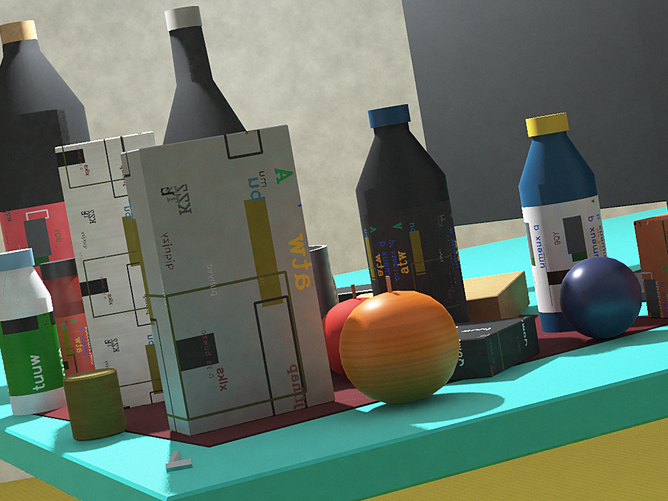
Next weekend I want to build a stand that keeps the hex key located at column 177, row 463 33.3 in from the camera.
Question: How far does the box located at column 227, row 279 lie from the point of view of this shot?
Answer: ~40.4 in

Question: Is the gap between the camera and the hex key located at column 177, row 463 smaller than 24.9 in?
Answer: No

